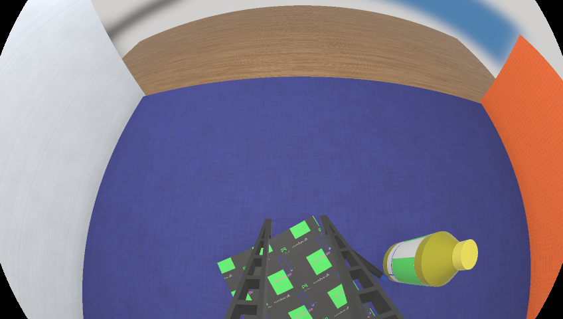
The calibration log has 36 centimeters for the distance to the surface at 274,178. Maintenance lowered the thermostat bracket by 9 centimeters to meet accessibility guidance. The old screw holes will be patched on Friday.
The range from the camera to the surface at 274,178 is 36 centimeters.
